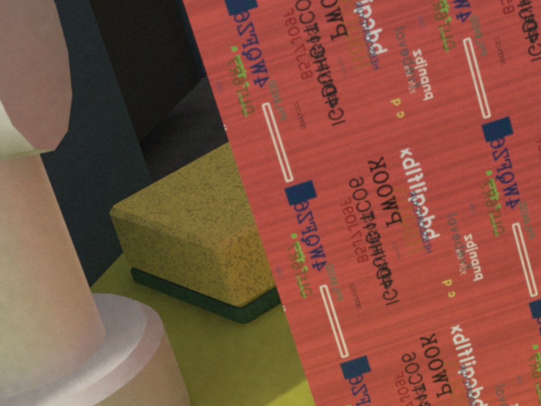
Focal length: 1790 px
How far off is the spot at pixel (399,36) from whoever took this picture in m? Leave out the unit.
0.454

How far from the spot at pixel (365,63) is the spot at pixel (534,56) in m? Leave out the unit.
0.044

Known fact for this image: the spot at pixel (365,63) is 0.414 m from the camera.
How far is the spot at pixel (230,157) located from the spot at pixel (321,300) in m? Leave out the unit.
0.167

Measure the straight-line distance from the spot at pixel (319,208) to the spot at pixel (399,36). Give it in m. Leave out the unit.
0.046

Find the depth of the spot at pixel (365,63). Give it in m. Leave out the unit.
0.414

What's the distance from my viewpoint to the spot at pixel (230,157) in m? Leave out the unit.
0.595

